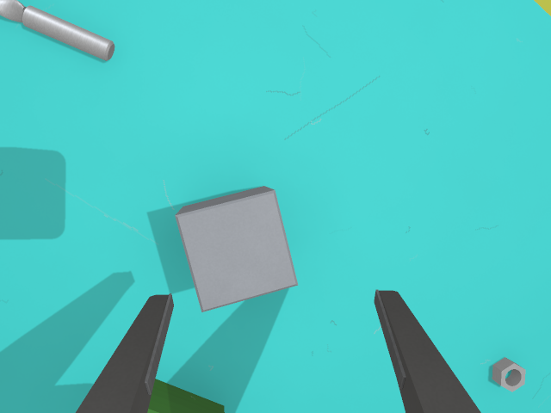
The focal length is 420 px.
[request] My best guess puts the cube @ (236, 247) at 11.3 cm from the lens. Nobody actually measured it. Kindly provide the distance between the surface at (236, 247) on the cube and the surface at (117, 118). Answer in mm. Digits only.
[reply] 77
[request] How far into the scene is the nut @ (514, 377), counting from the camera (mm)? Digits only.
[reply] 207
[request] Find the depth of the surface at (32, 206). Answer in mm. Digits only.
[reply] 172
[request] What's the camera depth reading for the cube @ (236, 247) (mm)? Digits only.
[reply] 148
